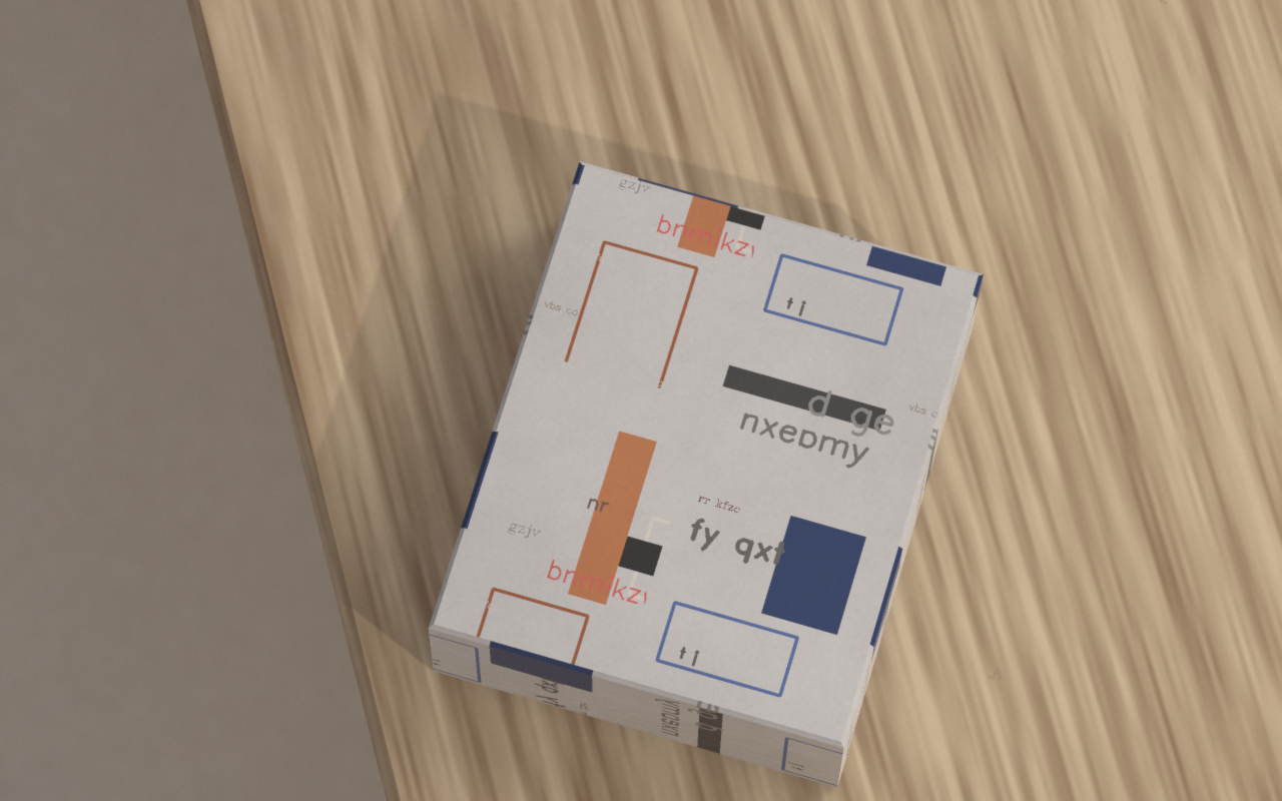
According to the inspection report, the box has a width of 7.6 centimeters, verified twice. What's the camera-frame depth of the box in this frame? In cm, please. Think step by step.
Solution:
True span ≈ 7.6 cm, as given
Opposite edges: (499, 411), (911, 532)
Span in the image = √((911 − 499)² + (532 − 411)²) = 429 px
Focal length ≈ 5160 px
Distance from the camera = focal length × true span ÷ span in the image = 5160 × 7.6 ÷ 429 = 91.4 cm
